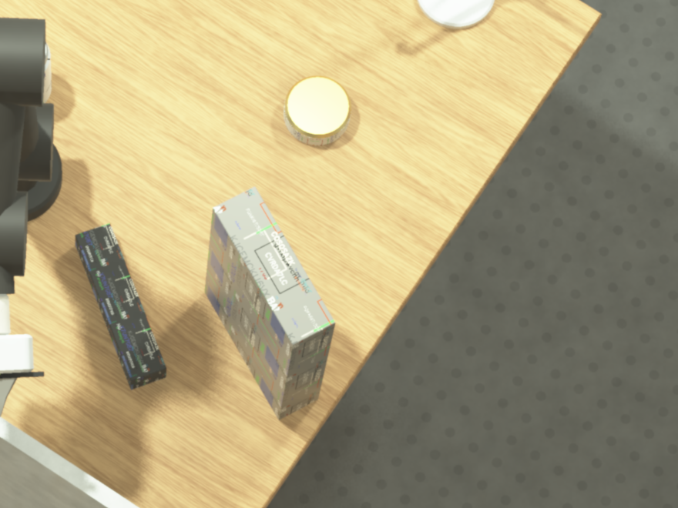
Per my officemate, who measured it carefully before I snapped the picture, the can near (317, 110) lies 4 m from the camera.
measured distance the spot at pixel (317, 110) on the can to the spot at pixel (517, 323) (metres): 0.96
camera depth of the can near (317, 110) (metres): 4
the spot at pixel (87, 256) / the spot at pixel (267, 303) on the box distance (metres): 0.36
